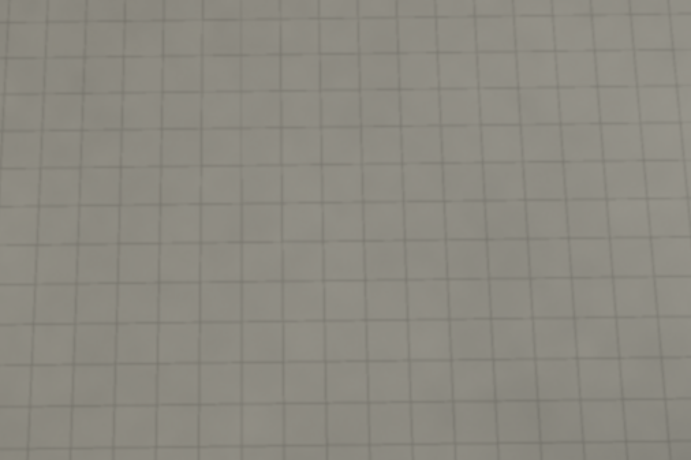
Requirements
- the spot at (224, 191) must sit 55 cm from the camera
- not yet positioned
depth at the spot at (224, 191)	48 cm
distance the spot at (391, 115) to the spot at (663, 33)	9 cm
